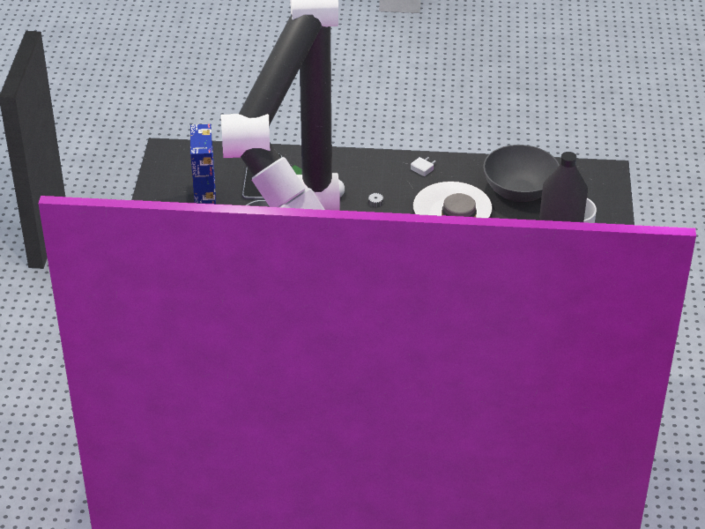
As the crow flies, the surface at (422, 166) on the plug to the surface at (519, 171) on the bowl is 0.2 metres.
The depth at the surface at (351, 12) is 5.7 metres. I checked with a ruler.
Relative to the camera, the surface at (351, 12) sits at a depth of 5.7 metres.
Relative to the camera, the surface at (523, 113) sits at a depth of 5.3 metres.
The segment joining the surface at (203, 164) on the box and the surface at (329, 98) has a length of 0.4 metres.
